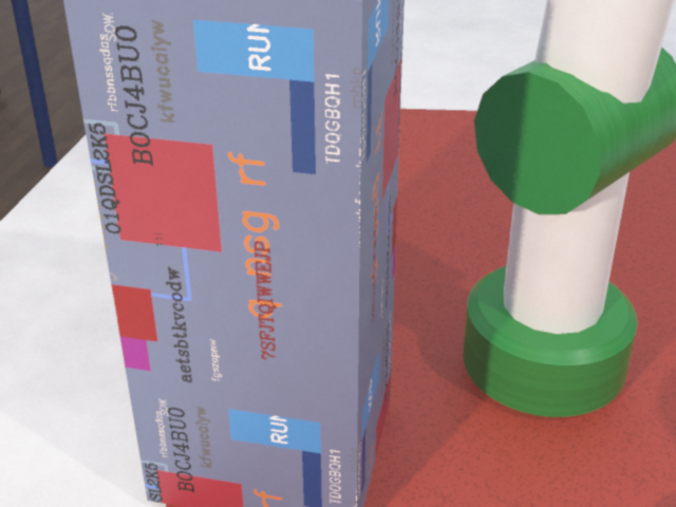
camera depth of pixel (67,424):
15.7 inches
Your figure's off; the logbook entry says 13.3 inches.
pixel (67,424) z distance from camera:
13.3 inches
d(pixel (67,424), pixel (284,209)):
5.9 inches
